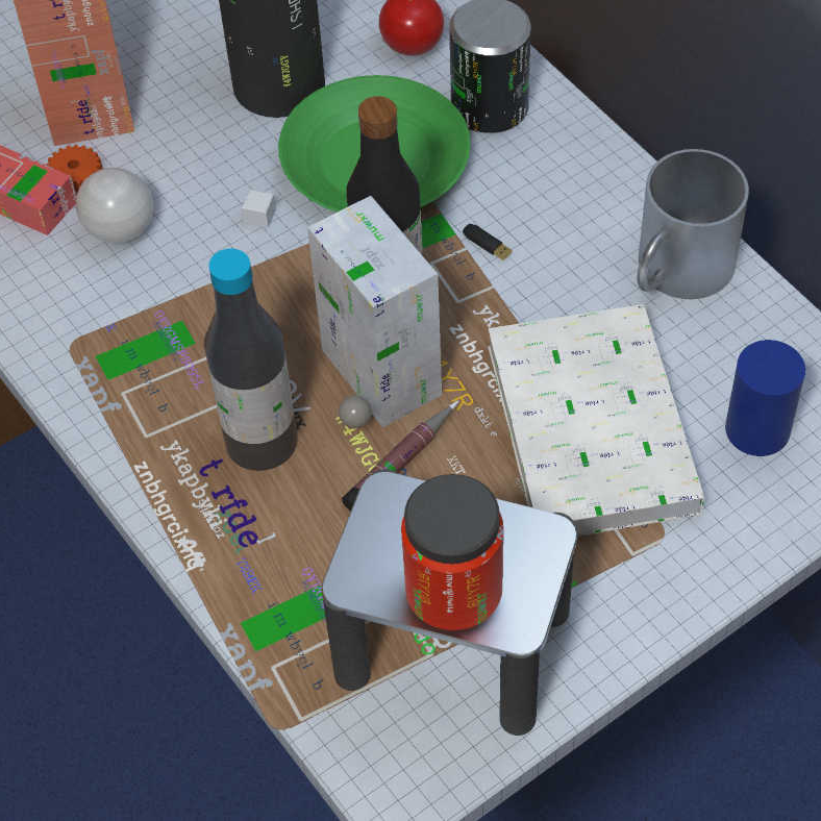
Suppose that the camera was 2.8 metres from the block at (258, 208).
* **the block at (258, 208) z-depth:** 2.8 metres
